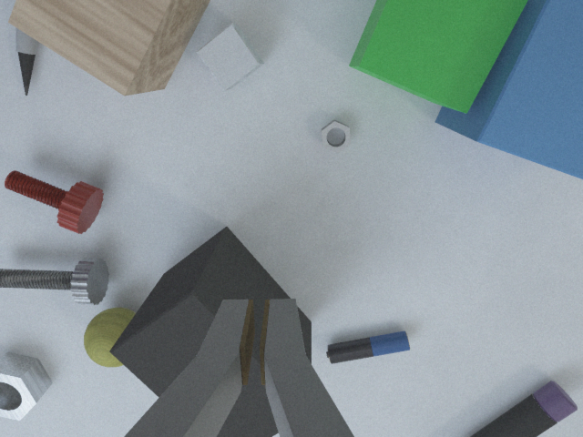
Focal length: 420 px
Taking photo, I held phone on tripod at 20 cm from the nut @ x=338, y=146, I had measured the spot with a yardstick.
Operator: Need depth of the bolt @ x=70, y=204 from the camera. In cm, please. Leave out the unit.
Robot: 19.7
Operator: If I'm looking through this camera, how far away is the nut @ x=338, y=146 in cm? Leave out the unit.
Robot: 20
